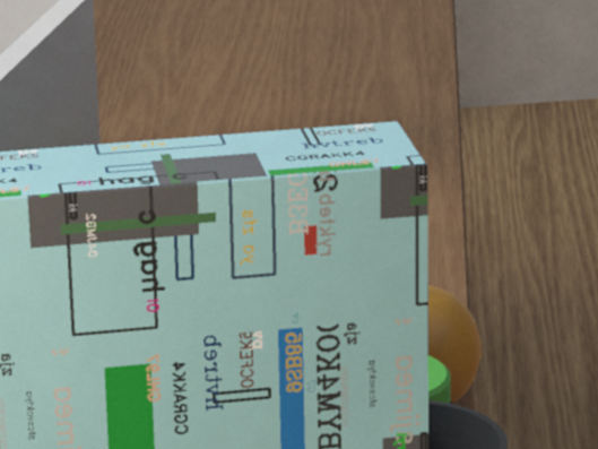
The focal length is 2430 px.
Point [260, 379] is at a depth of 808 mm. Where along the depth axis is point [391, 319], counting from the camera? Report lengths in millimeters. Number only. 809
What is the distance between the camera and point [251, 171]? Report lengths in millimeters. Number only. 788
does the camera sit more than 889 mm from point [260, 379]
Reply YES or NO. NO
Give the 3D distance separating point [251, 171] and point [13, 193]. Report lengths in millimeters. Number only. 78
